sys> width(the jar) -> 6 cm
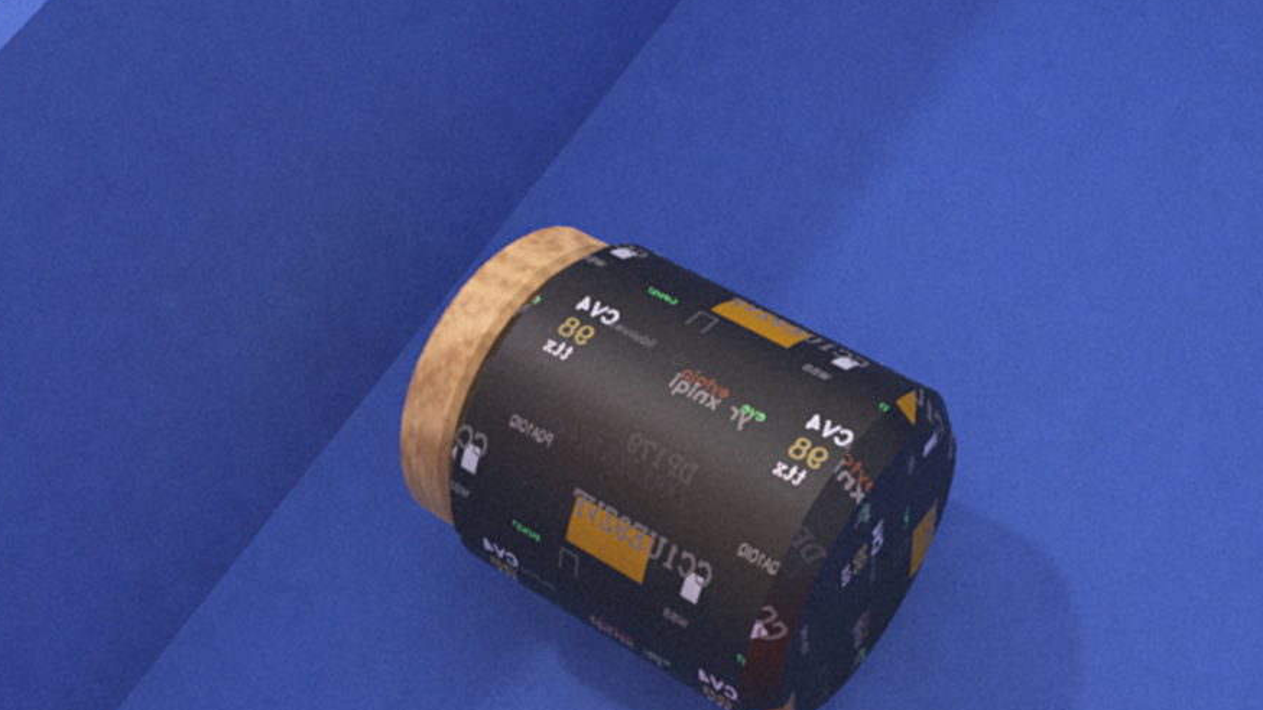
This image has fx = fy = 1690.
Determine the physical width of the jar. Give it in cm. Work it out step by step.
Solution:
Real size = 6.0 cm (given)
So the width is 6.0 cm.
